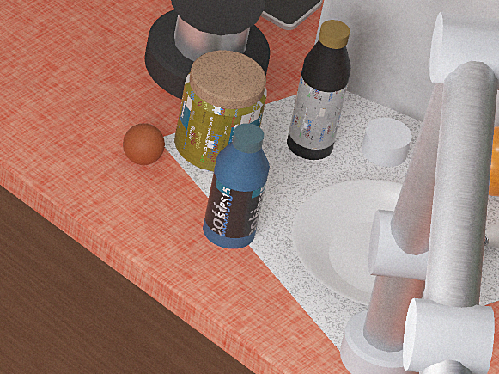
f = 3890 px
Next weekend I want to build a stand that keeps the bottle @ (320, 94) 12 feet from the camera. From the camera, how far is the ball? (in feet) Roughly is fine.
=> 13
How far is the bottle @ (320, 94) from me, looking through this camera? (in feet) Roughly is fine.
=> 13
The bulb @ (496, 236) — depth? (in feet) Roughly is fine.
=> 13
